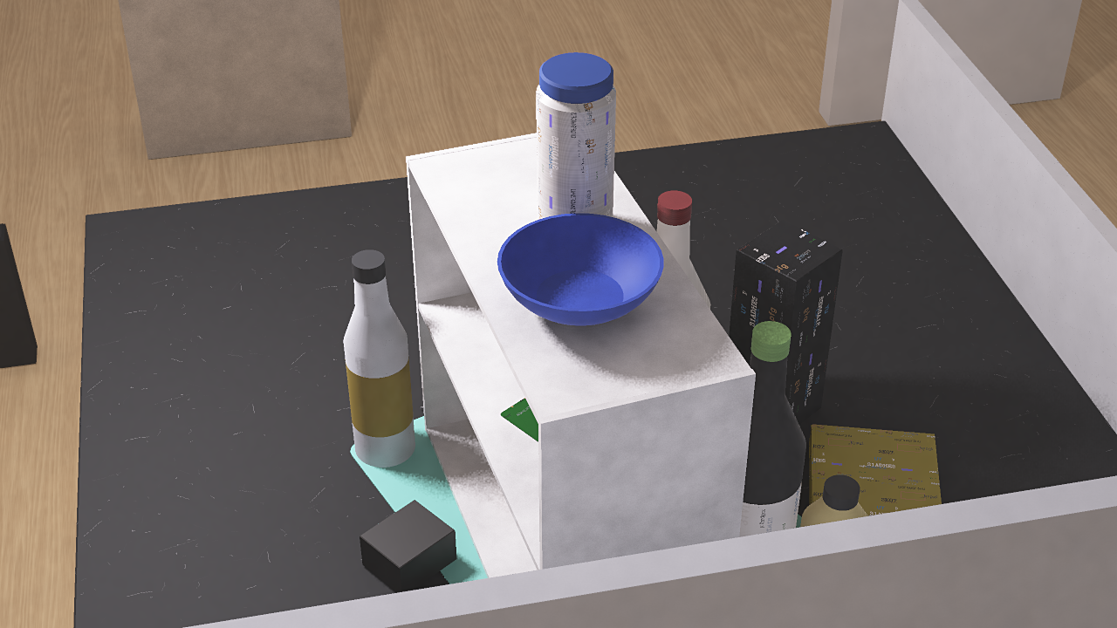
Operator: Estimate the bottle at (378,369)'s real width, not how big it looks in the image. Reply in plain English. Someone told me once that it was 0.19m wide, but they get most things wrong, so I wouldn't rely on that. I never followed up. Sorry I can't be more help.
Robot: I'd put it at 0.06m.
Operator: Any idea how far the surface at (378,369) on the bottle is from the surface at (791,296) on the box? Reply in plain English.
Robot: About 0.39m, straight-line.
